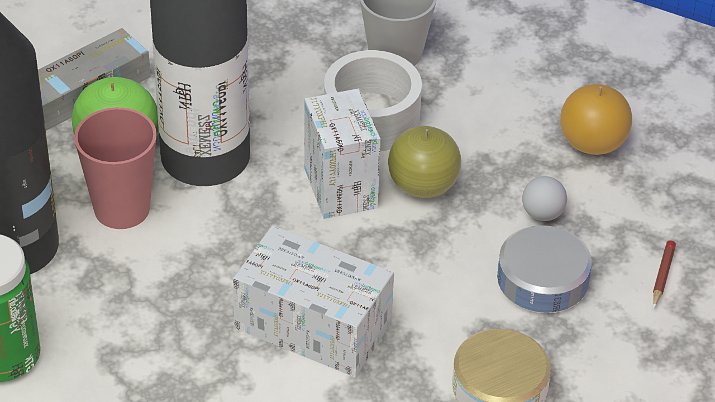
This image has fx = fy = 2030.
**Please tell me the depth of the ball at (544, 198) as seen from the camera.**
1.91m

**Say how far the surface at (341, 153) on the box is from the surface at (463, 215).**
0.15m

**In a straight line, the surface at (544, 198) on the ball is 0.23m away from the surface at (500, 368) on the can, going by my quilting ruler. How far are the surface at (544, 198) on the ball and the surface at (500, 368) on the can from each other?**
0.23m

